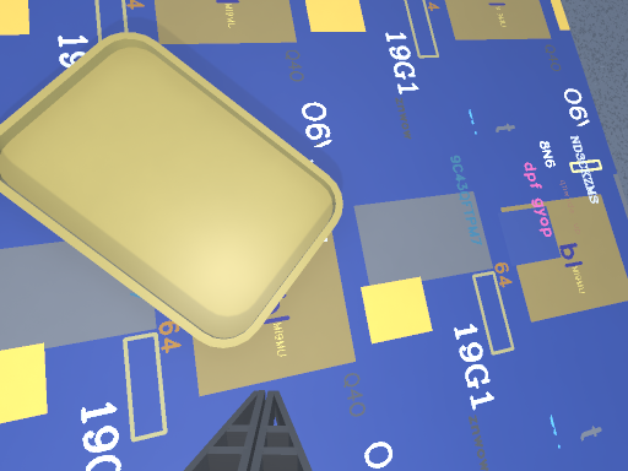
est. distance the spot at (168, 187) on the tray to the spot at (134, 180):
3 cm
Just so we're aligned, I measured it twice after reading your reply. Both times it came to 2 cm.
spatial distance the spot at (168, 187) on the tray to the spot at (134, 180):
2 cm
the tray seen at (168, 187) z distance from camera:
22 cm
